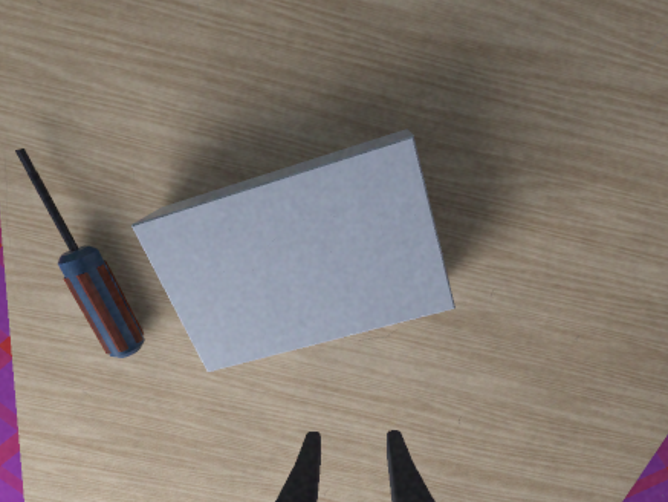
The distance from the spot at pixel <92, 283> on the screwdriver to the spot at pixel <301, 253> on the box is 10.7 cm.
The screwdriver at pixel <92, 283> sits 22.5 cm from the camera.
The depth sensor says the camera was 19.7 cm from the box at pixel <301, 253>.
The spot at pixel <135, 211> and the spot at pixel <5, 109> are 6.7 cm apart.
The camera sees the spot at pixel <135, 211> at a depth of 23.1 cm.
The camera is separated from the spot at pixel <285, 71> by 20.6 cm.
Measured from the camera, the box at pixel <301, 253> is 19.7 cm away.
